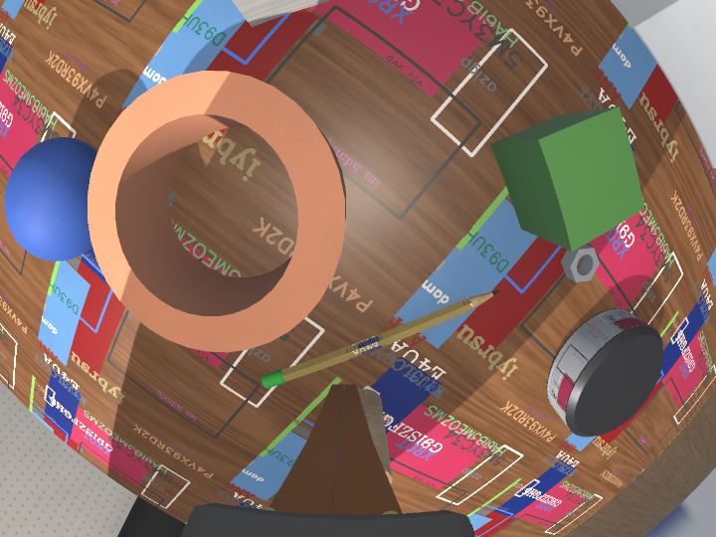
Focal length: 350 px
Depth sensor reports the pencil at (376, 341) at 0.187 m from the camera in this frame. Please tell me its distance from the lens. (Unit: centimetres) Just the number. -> 18.7
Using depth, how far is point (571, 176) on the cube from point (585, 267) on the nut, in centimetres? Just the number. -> 8.8
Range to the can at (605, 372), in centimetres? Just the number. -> 16.7
